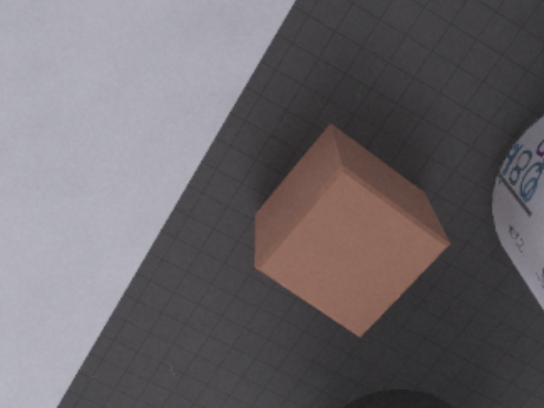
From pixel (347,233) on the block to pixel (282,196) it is 34 millimeters.
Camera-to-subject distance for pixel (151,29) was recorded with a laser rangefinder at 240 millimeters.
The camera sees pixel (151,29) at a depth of 240 millimeters.
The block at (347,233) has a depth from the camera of 223 millimeters.
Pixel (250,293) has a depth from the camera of 279 millimeters.
